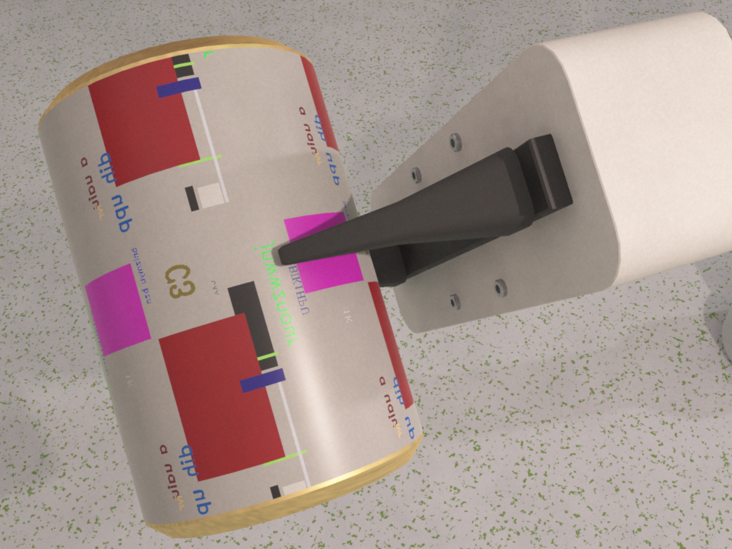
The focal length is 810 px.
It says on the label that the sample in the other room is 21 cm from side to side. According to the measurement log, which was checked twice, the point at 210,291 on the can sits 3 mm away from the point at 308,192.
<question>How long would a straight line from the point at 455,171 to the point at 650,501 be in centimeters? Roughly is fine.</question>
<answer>31 cm</answer>
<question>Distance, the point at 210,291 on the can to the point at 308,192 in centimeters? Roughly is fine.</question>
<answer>3 mm can't be right. It looks like about 3 cm.</answer>
